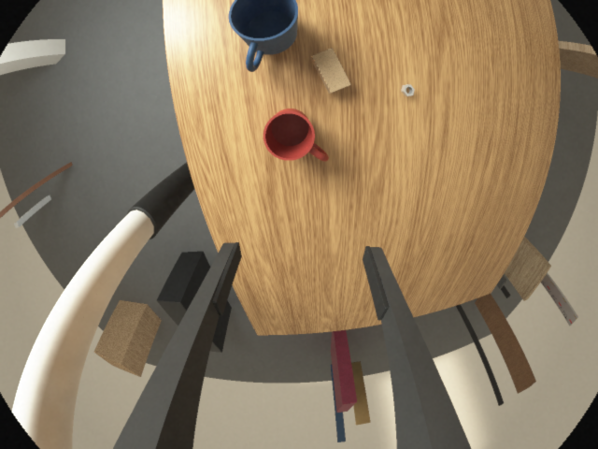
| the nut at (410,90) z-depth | 27.4 cm |
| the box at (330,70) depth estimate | 24.9 cm |
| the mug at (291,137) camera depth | 32.5 cm |
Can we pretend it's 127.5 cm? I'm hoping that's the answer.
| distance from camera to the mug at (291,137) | 32.5 cm |
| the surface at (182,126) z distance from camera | 30.6 cm |
